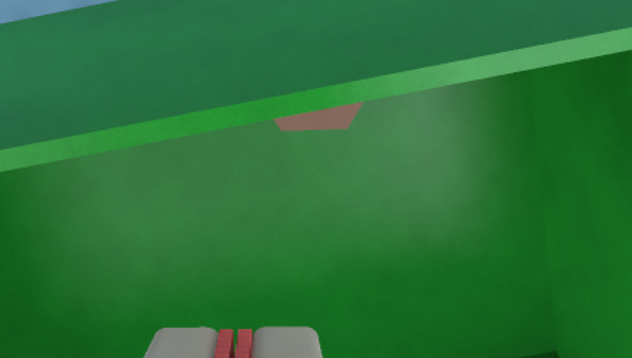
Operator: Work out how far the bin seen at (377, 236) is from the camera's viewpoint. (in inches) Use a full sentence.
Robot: Measured from the camera, the bin seen at (377, 236) is 8.2 in away.
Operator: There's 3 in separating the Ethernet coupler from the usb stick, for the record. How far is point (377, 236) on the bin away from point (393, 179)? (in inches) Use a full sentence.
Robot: Going straight from point (377, 236) on the bin to point (393, 179) covers 0.7 in.
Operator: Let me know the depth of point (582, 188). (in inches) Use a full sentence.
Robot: Seen from the camera, point (582, 188) lies at a depth of 6.5 in.
